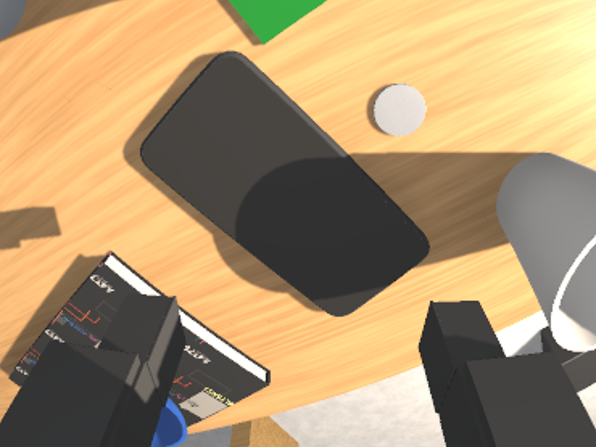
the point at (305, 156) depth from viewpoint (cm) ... 18
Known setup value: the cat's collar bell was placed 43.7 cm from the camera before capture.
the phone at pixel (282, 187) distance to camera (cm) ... 18.8
